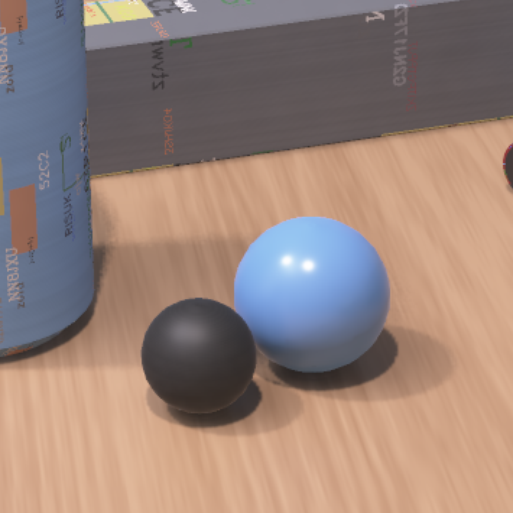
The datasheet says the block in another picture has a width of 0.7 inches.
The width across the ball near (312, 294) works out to 1.6 inches.
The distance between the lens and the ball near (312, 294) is 25 inches.
